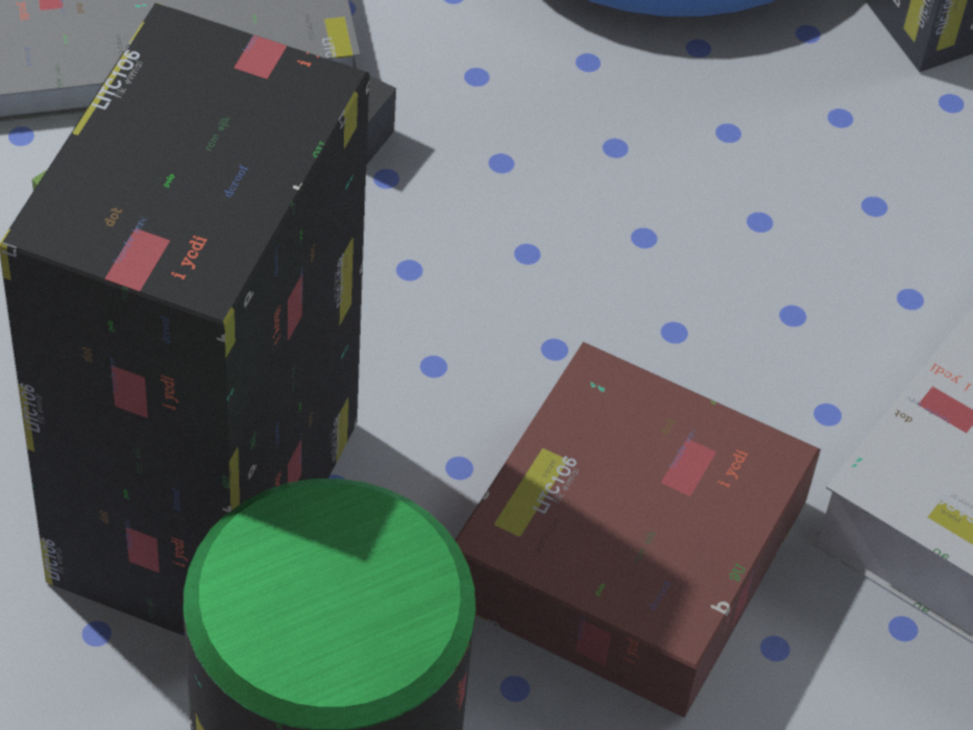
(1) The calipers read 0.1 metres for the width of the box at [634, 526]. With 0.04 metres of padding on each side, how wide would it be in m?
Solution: 0.18 metres
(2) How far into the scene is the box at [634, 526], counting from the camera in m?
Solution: 0.961 metres
